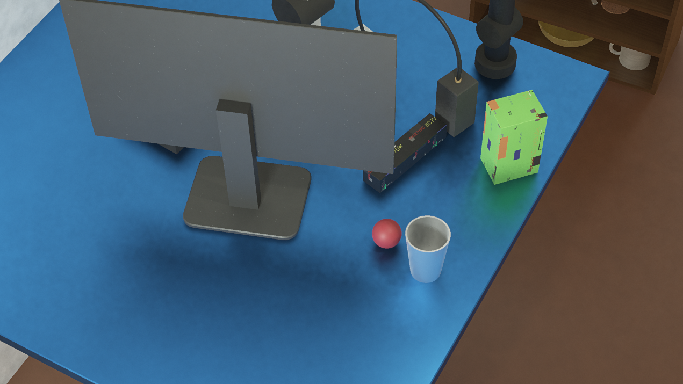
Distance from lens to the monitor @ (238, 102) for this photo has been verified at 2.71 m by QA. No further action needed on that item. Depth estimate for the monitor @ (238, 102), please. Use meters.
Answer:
2.71 m.
